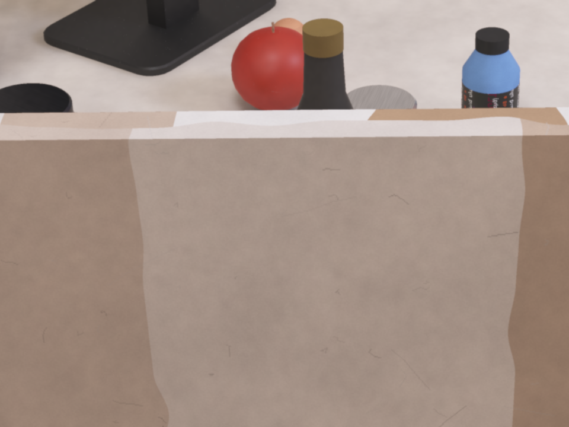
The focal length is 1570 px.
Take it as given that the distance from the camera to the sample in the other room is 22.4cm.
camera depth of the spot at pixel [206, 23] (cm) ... 165.6
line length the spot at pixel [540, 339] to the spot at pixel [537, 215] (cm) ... 5.6
